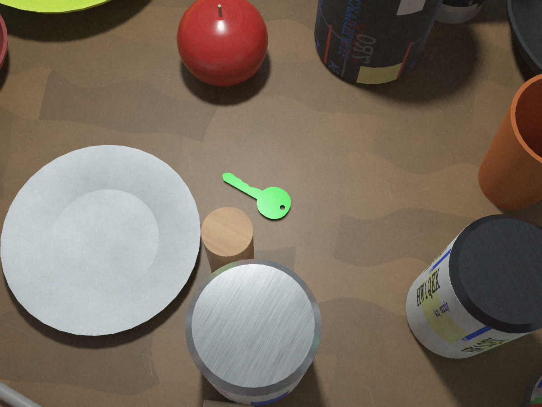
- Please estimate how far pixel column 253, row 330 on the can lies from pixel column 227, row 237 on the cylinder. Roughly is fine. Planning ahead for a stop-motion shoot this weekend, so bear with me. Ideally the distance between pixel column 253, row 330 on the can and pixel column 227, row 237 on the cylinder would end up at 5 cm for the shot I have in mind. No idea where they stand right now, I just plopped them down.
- Somewhere around 6 cm.
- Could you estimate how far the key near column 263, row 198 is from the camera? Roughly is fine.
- The key near column 263, row 198 sits about 49 cm away.
